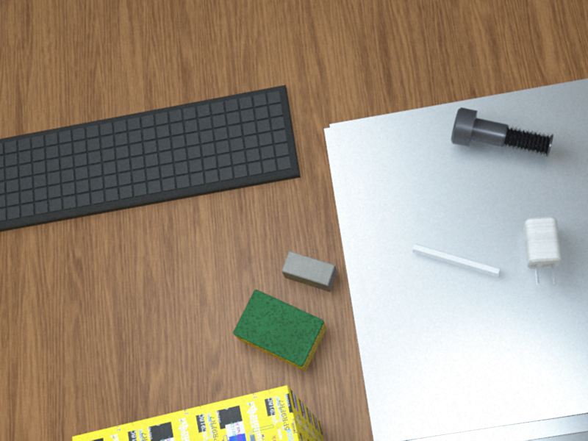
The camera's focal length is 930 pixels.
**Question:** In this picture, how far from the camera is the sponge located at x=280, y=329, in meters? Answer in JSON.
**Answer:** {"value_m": 1.1}

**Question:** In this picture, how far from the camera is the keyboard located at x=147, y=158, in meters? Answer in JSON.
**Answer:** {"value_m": 1.22}

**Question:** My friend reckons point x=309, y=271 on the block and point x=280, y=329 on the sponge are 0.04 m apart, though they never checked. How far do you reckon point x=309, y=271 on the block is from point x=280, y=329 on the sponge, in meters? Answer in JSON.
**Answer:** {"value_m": 0.08}

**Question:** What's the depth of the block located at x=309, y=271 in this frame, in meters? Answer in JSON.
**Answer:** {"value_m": 1.12}

